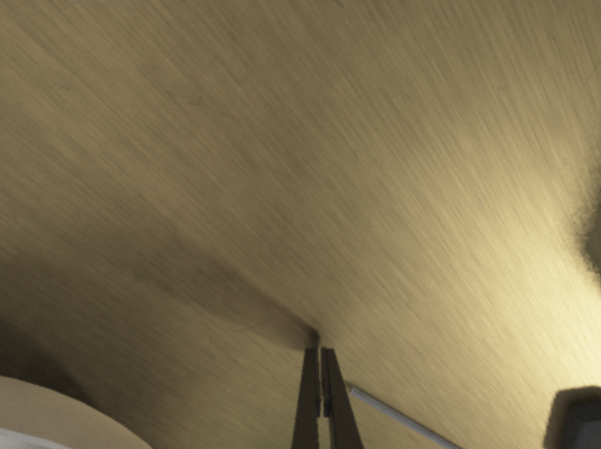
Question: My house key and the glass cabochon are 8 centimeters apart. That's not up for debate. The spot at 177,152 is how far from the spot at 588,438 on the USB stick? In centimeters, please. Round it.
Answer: ~19 centimeters

